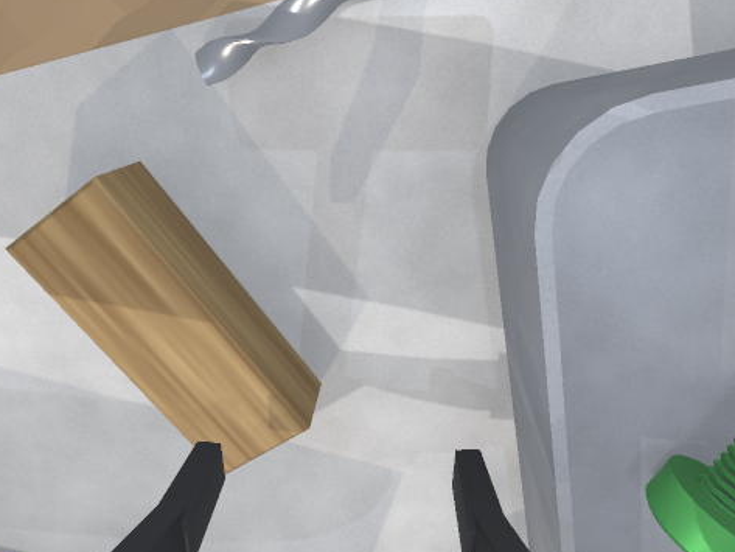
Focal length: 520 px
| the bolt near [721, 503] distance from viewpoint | 155 millimetres |
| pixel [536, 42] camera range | 137 millimetres |
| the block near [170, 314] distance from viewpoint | 144 millimetres |
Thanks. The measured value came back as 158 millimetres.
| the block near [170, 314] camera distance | 158 millimetres |
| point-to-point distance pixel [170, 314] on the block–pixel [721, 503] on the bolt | 187 millimetres |
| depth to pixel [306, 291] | 185 millimetres |
